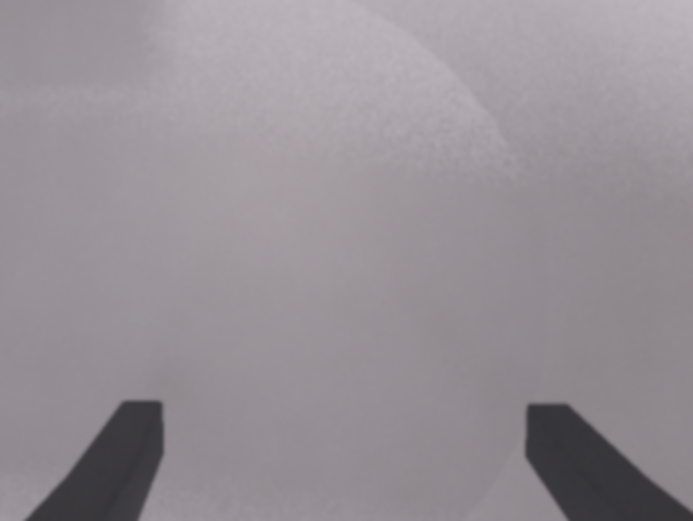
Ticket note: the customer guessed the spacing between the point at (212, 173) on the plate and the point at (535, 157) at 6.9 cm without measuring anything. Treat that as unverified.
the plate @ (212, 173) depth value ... 14.3 cm
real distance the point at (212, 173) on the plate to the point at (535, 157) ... 6.7 cm
